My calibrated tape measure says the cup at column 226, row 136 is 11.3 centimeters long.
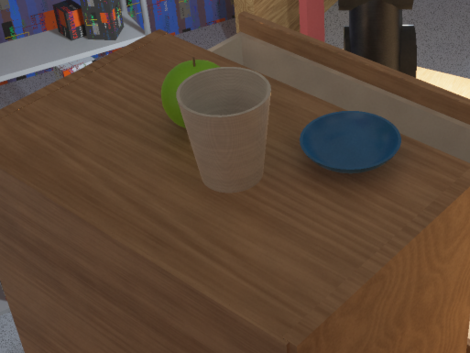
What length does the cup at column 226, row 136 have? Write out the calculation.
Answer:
Actual size = 11.3 cm (your figure)
There's nothing to calculate: the length is 11.3 cm.
